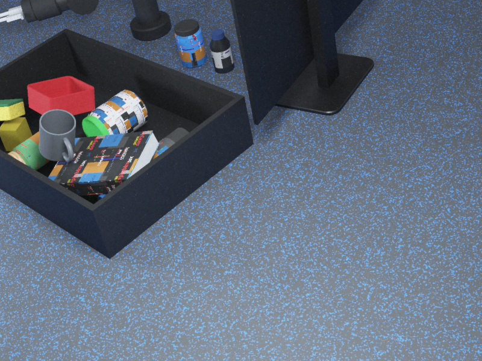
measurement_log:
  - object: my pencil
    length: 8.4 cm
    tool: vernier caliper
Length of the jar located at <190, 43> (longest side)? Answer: 12 cm.
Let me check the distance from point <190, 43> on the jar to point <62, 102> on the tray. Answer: 38 cm.
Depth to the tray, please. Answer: 177 cm.
